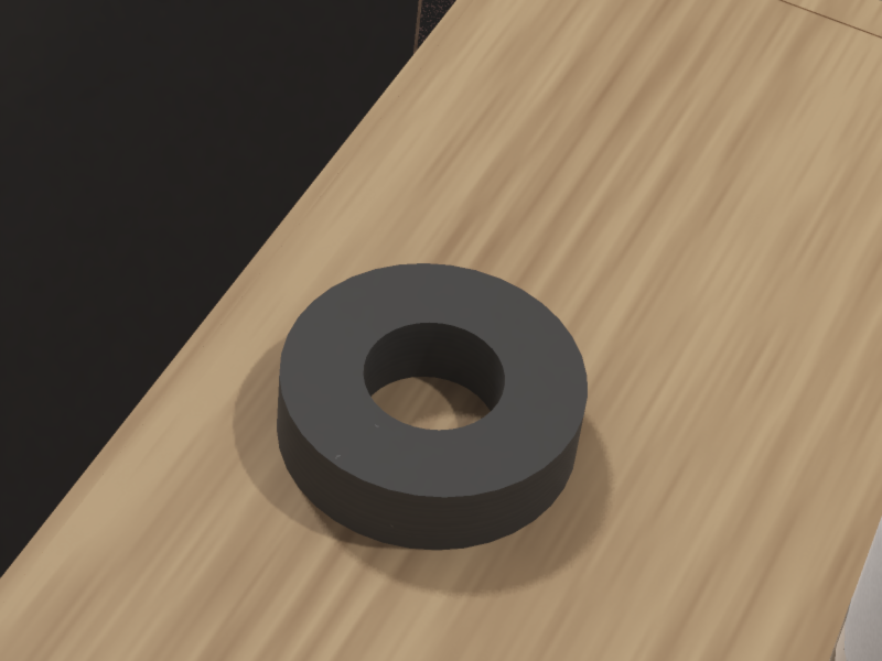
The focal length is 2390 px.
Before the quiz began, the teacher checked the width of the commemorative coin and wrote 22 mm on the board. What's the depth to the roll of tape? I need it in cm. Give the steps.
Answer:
Physical size ≈ 6.8 cm
Endpoints: (279, 376), (579, 436)
Size in pixels = √((579 - 279)² + (436 - 376)²) = 306 px
Distance = focal length · physical size / size in pixels = 2390 · 6.8 / 306 = 53.1 cm
